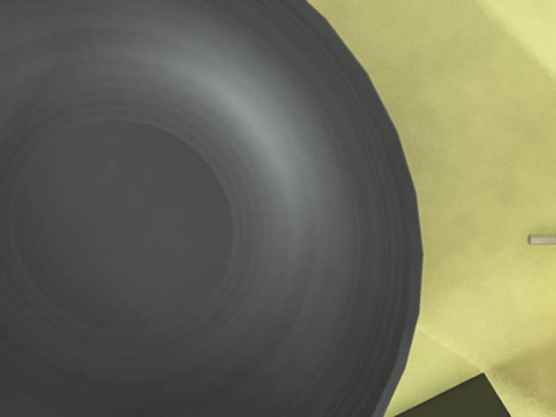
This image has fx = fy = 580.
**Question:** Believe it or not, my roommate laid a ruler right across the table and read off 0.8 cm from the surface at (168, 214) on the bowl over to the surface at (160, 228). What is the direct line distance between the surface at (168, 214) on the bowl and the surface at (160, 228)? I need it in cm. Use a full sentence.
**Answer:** The straight-line distance between the surface at (168, 214) on the bowl and the surface at (160, 228) is 0.8 cm.

